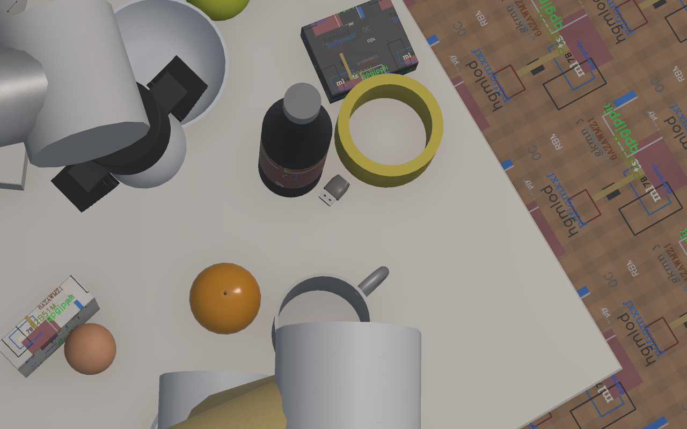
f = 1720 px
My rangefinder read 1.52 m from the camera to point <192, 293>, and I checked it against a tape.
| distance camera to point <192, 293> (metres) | 1.52 |
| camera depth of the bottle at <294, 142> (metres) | 1.42 |
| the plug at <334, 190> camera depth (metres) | 1.58 |
